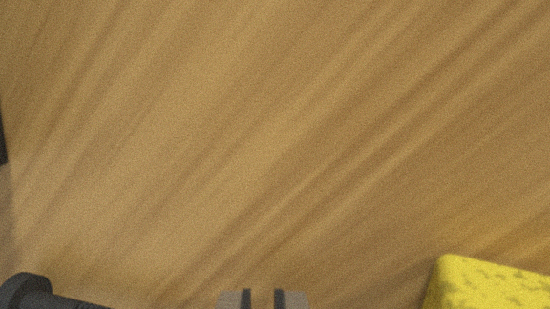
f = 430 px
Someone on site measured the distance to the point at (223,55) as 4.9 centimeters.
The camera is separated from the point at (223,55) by 4.9 centimeters.
